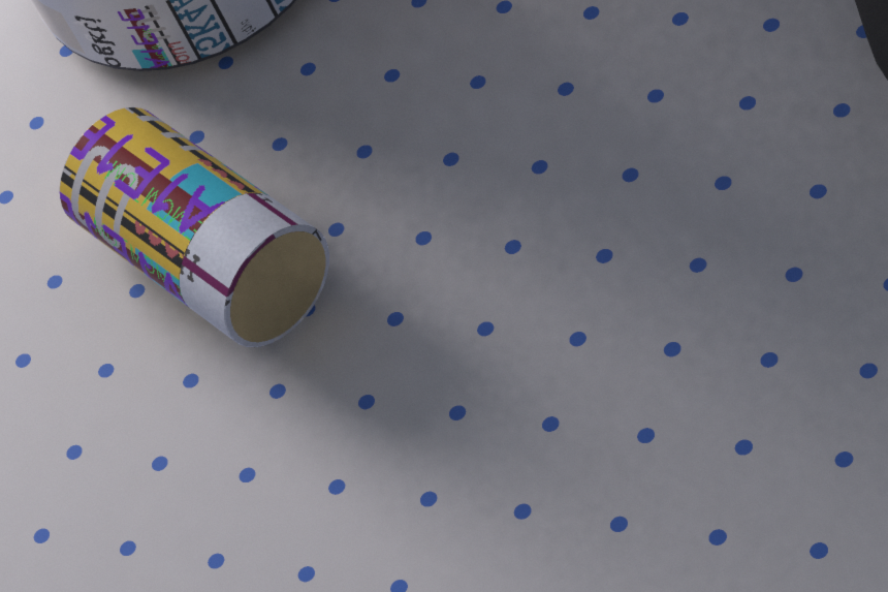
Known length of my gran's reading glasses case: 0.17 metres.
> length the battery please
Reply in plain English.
The span of the battery along its longest direction is 0.055 metres.
